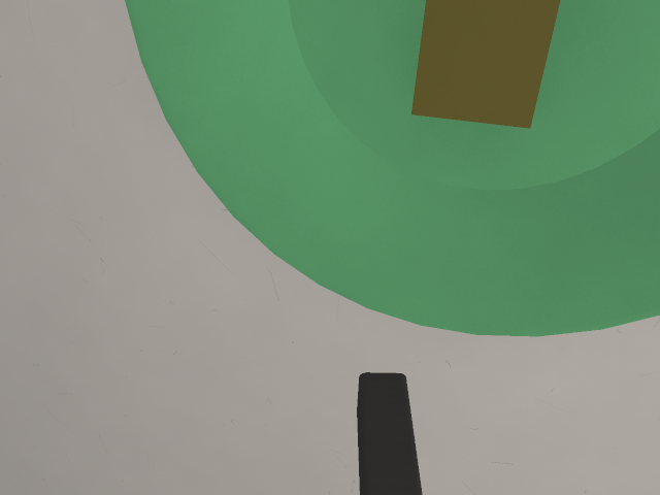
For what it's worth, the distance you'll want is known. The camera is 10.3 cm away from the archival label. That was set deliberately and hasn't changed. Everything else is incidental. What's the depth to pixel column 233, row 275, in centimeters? 24.4
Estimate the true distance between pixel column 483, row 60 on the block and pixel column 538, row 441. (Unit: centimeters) 17.6
